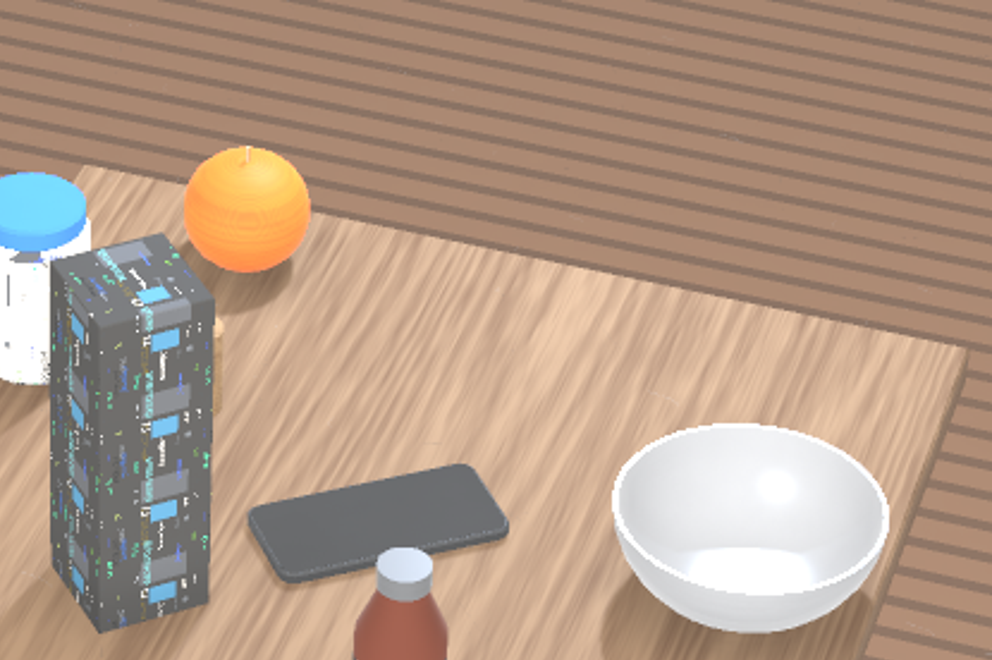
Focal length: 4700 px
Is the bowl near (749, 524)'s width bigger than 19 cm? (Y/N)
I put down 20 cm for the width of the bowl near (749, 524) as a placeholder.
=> N
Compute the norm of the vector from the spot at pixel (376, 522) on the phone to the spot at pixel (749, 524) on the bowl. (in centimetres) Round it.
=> 22 cm
